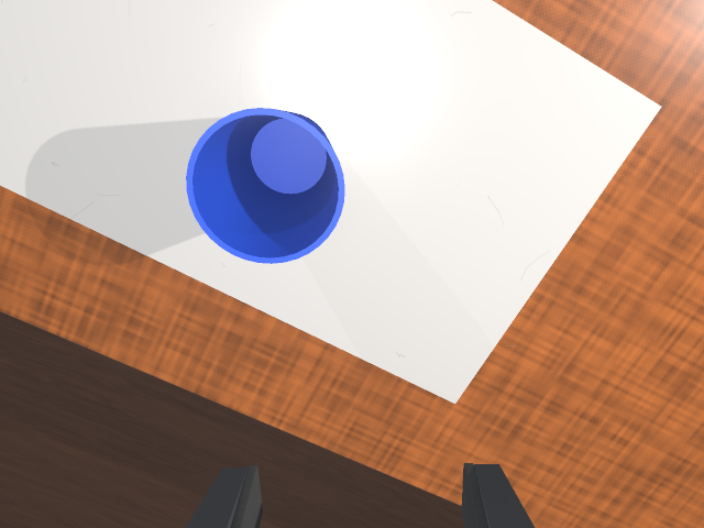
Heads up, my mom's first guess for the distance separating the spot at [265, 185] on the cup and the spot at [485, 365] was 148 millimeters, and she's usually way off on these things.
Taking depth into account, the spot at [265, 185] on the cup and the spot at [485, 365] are 195 millimeters apart.
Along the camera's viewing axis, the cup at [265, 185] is 367 millimeters out.
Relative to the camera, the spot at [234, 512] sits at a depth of 104 millimeters.
